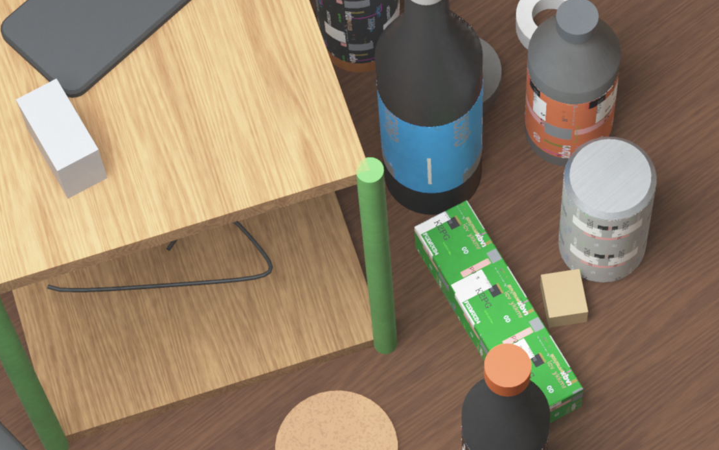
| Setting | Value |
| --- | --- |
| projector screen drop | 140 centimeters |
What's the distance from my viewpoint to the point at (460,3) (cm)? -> 189 centimeters
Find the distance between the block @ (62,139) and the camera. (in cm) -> 147 centimeters
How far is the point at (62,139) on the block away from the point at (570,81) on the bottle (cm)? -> 42 centimeters
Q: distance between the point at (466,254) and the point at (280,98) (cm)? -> 29 centimeters
